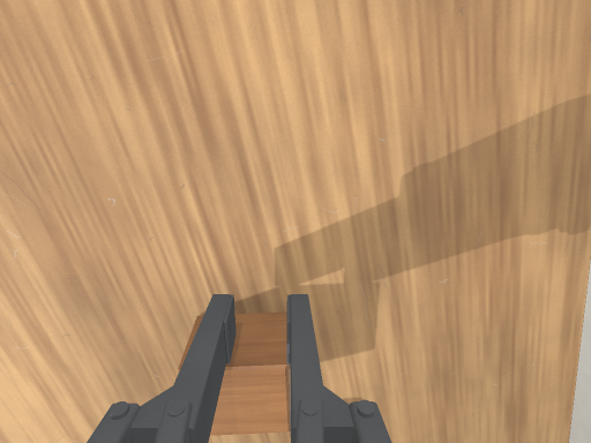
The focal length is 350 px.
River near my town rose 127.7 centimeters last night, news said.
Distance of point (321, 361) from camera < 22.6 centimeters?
yes
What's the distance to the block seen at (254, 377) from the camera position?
14.7 centimeters
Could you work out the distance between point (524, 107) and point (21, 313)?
25.3 centimeters
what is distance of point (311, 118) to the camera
14.5 centimeters
